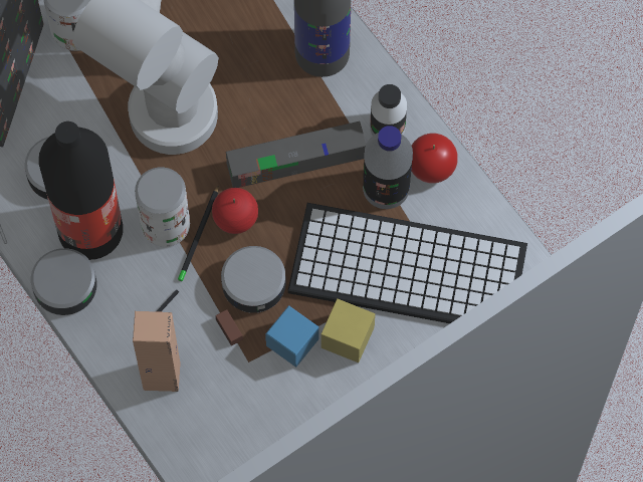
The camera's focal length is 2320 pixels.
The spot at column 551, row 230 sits 4.11m from the camera.
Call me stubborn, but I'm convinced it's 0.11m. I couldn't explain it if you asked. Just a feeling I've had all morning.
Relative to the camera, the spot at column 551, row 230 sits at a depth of 4.11m.
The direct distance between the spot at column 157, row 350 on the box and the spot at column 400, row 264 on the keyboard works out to 0.38m.
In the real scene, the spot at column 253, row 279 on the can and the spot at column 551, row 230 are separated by 1.17m, point to point.
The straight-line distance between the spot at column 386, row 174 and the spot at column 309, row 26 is 0.23m.
